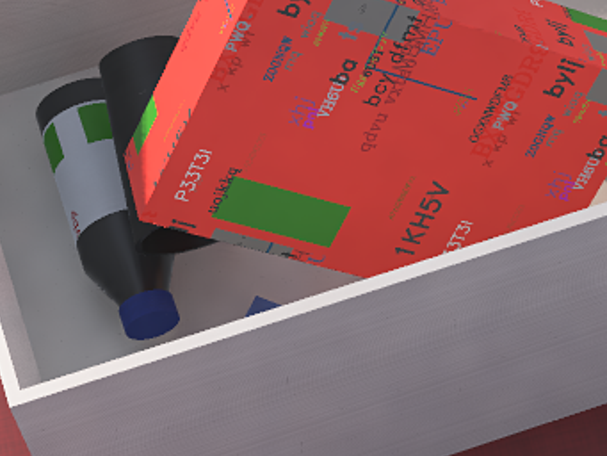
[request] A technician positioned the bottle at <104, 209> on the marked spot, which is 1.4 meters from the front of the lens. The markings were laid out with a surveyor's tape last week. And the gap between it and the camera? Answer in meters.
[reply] 1.4 meters
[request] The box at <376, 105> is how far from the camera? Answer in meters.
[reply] roughly 1.278 meters
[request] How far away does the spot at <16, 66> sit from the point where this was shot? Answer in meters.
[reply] roughly 1.48 meters
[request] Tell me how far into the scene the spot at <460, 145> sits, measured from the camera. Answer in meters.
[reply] roughly 1.303 meters
